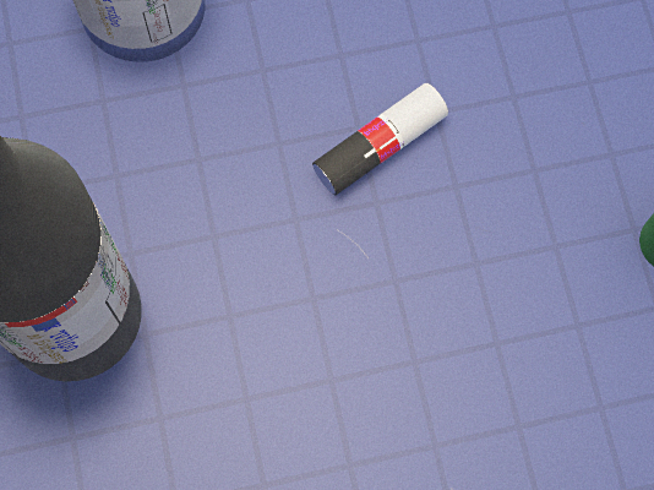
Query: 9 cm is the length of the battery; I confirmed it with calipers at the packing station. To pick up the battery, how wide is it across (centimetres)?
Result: 2.4 cm
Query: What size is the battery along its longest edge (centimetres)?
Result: 9 cm
